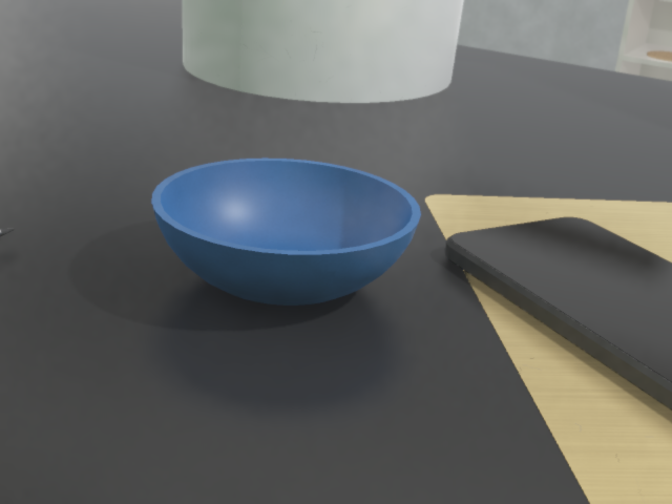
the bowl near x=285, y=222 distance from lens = 36.8 cm
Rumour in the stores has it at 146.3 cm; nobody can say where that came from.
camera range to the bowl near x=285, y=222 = 36.8 cm
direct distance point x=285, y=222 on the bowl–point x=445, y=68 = 30.2 cm
